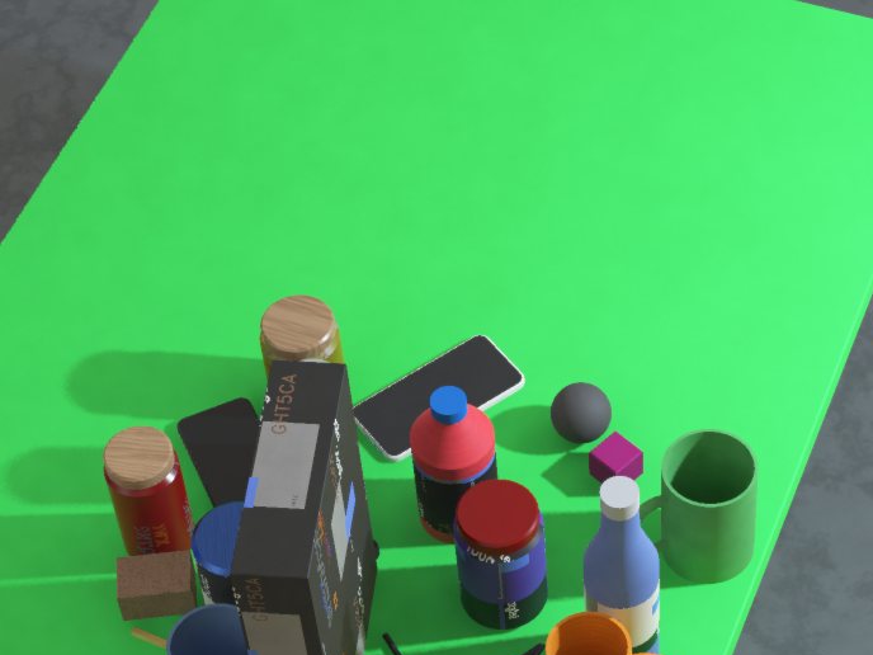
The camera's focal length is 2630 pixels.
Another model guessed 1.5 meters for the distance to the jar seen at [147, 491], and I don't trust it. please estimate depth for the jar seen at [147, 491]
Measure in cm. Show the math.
True size ≈ 6.0 cm
Endpoints: (111, 500), (183, 482)
Size in pixels = √((183 - 111)² + (500 - 482)²) = 74 px
Distance from the camera = focal length · true size / size in pixels = 2630 · 6.0 / 74 = 213.2 cm
